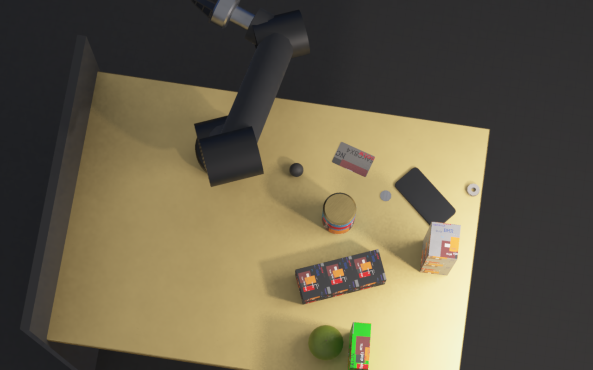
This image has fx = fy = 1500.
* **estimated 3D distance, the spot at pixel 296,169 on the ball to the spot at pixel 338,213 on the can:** 0.17m
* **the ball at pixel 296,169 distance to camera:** 3.38m
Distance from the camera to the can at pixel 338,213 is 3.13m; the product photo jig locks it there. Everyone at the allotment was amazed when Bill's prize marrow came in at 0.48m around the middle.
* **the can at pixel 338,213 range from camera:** 3.13m
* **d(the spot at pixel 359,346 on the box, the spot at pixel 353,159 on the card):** 0.45m
